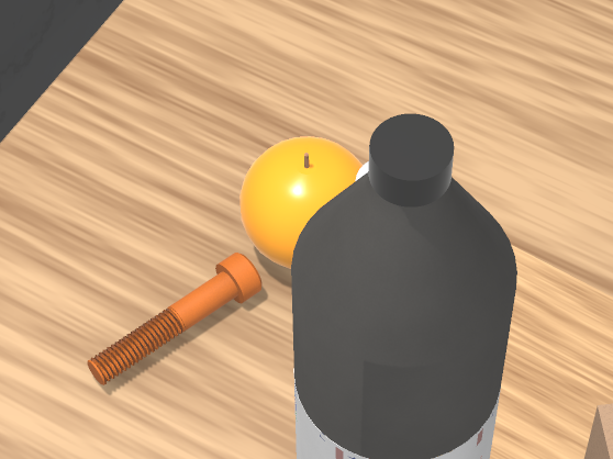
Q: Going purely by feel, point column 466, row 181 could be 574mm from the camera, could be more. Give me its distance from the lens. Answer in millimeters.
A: 1020mm
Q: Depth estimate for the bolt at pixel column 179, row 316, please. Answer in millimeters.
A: 948mm
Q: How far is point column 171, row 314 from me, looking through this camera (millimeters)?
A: 948mm
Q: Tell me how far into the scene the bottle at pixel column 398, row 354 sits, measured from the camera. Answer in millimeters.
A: 678mm
